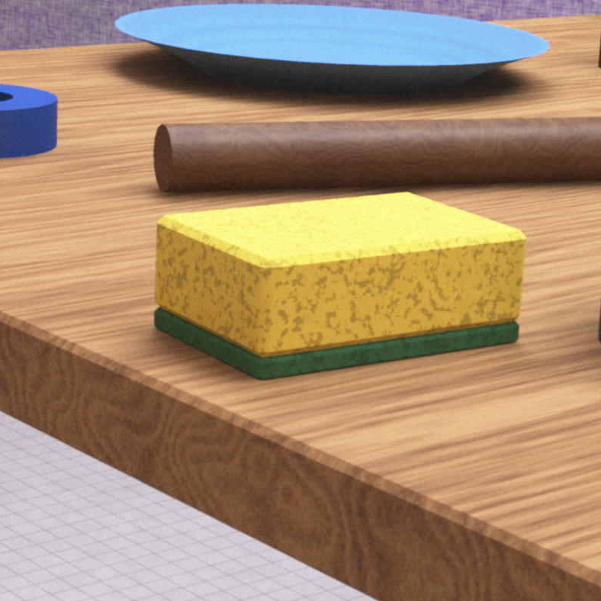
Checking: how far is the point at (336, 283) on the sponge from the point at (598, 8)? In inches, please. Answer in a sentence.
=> Measured in 3D, the distance from the point at (336, 283) on the sponge to the point at (598, 8) is 128.3 inches.
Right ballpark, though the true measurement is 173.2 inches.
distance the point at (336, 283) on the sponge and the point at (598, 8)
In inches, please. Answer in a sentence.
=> In the real scene, the point at (336, 283) on the sponge and the point at (598, 8) are separated by 173.2 inches, point to point.
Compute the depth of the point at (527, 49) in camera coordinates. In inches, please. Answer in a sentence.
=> The point at (527, 49) sits 54.9 inches from the camera.
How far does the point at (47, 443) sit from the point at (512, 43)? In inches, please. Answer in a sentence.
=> The point at (512, 43) and the point at (47, 443) are 95.1 inches apart.
